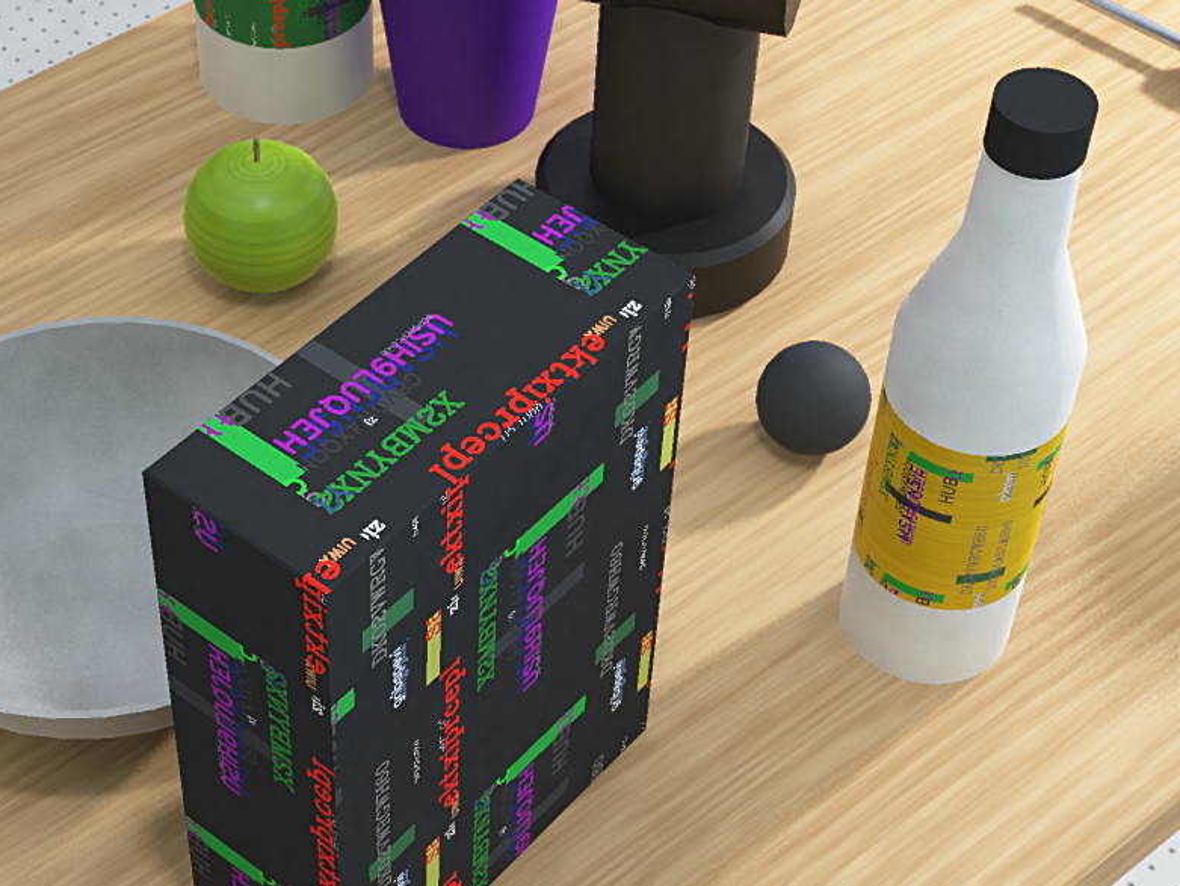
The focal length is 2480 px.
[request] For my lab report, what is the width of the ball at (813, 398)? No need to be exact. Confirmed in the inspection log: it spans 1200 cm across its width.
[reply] It looks closer to 4 cm, so I'd double-check that 1200 cm.
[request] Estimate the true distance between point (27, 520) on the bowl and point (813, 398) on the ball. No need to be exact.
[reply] 29 cm
